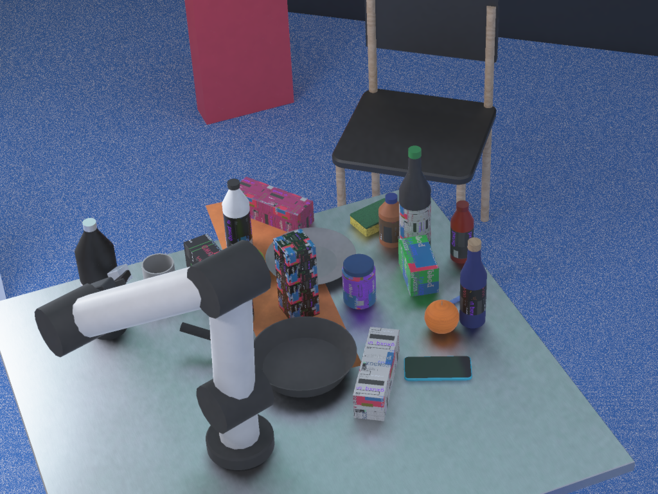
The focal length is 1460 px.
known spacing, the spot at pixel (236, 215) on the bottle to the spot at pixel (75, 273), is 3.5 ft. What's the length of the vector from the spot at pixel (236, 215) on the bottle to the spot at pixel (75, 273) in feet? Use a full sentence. Measured in 3D, the distance from the spot at pixel (236, 215) on the bottle to the spot at pixel (75, 273) is 3.5 ft.
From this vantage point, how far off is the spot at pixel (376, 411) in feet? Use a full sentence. The spot at pixel (376, 411) is at a depth of 7.5 ft.
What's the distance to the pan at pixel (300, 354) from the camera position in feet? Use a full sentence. The range from the camera to the pan at pixel (300, 354) is 7.9 ft.
